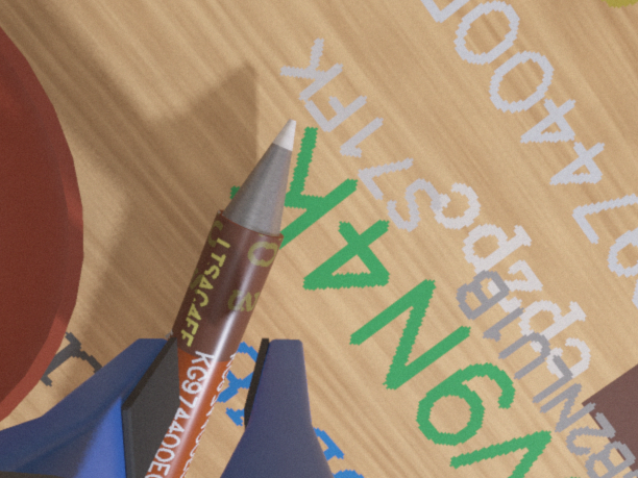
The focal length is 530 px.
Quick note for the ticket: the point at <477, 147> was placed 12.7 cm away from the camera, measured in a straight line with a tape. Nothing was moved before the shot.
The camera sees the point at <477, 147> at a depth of 12.7 cm.
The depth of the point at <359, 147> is 12.6 cm.
